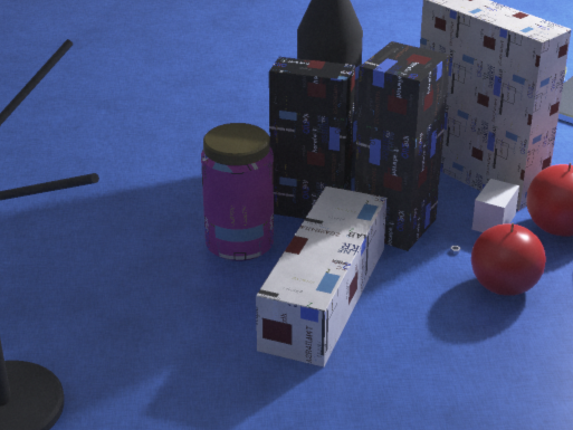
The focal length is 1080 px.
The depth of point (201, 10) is 177.7 cm.
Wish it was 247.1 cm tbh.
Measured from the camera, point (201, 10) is 177.7 cm away.
